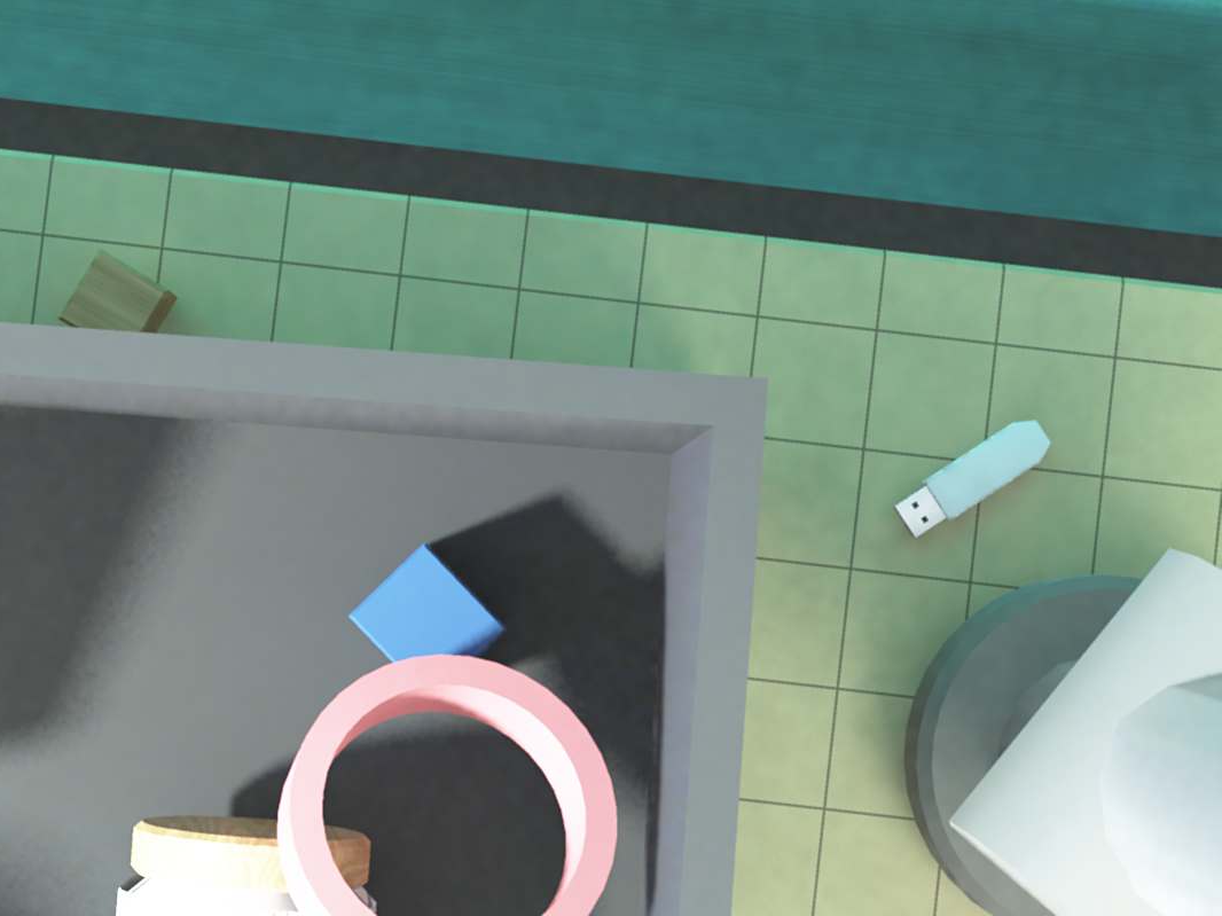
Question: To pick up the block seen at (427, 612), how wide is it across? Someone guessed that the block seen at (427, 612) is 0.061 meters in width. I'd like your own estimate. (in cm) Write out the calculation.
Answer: Distance ≈ 87.5 cm
Opposite edges: (390, 659), (466, 585)
Size in pixels = √((466 − 390)² + (659 − 585)²) = 106 px
Focal length ≈ 2930 px
Physical size = distance × size in pixels / focal length = 87.5 × 106 / 2930 = 3.2 cm
